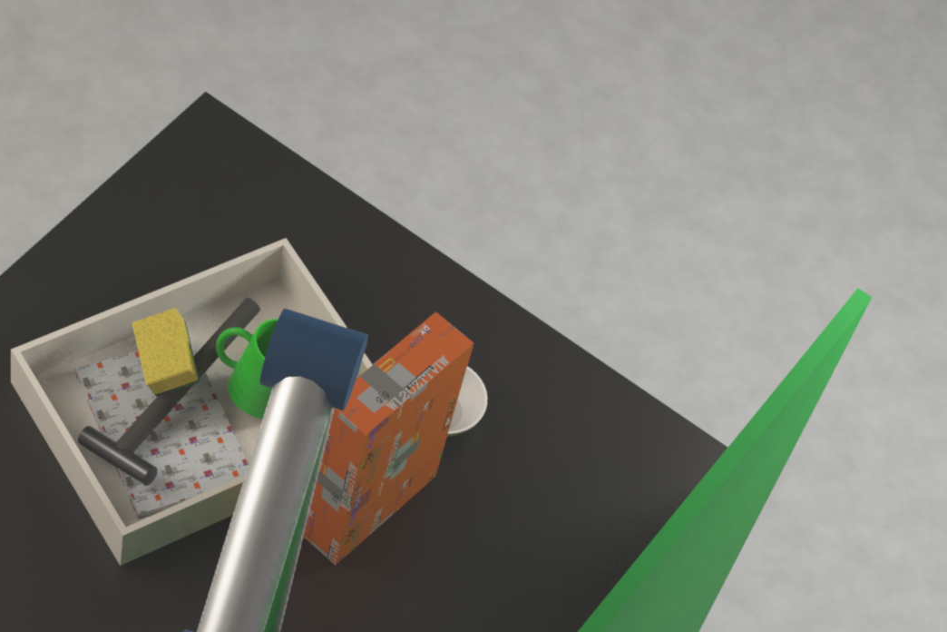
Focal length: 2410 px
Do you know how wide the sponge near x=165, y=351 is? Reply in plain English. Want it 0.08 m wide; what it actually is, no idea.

It measures about 0.07 m.

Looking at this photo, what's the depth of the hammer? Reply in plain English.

Estimated at 3.03 m.

